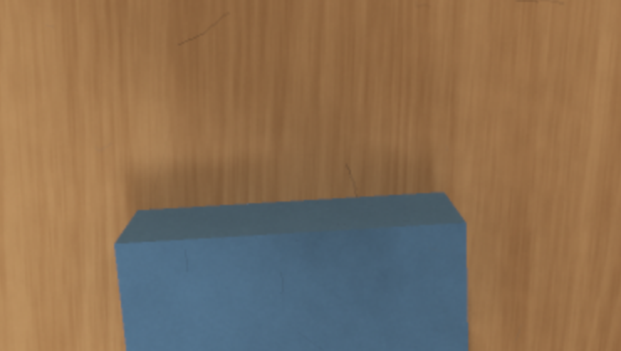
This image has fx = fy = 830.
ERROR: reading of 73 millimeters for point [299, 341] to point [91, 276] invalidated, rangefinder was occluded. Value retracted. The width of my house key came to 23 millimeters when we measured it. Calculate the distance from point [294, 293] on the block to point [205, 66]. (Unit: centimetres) About 5.3 cm
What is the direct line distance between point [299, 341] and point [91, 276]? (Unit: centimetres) About 5.3 cm
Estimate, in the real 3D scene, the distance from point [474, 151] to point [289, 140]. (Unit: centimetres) About 4.1 cm
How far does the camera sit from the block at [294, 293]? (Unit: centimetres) About 16.5 cm
